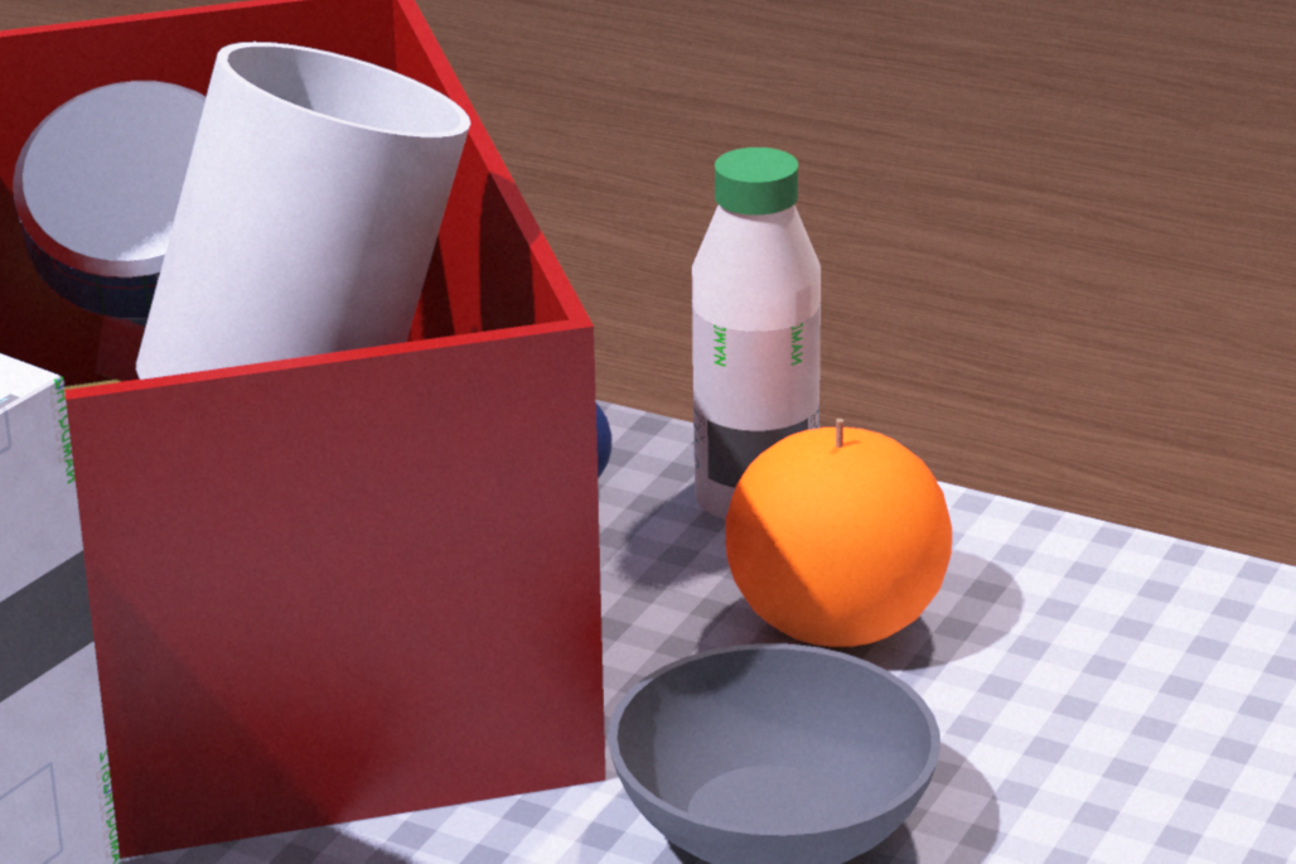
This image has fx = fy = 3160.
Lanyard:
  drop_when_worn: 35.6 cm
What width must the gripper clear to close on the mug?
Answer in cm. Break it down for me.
Distance from the camera: about 100.5 cm
Edges: (179, 201), (428, 266)
Apparent span = sqrt((428 - 179)^2 + (266 - 201)^2) = 257 px
Physical span = distance from the camera * apparent span / focal length = 100.5 * 257 / 3160 = 8.2 cm
